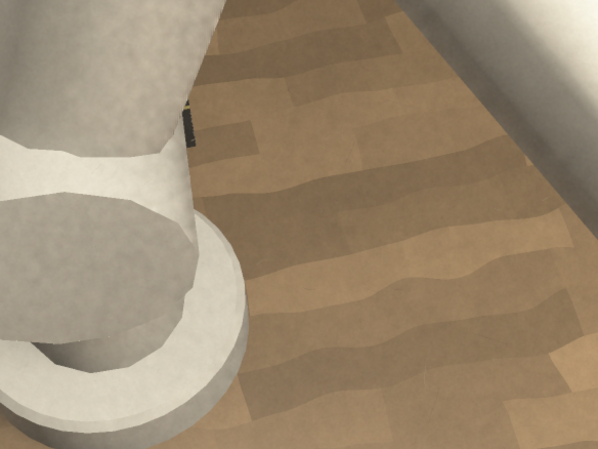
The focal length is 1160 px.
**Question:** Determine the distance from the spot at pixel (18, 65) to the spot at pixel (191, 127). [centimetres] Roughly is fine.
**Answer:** Approx. 27 cm.

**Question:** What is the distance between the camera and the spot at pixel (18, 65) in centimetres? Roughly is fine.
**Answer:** Approx. 40 cm.

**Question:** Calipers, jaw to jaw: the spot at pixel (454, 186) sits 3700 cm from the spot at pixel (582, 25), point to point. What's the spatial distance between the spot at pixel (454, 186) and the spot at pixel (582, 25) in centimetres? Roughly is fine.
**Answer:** It looks closer to 41 cm, so I'd double-check that 3700 cm.

